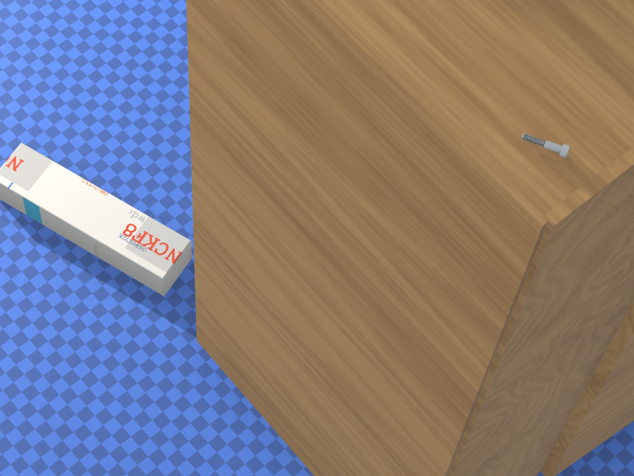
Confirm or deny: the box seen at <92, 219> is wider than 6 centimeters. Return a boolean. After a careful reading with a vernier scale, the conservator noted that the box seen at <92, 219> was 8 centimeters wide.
true
